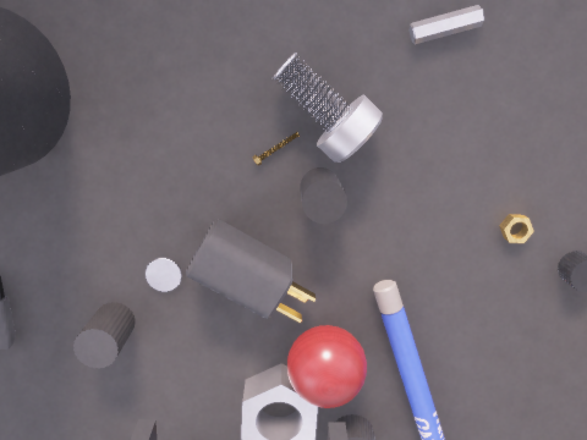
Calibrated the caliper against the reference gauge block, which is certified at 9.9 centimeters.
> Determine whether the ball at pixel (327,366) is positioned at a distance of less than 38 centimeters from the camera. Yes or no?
yes
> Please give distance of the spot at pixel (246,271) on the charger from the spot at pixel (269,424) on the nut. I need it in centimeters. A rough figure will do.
It's about 10 centimeters.
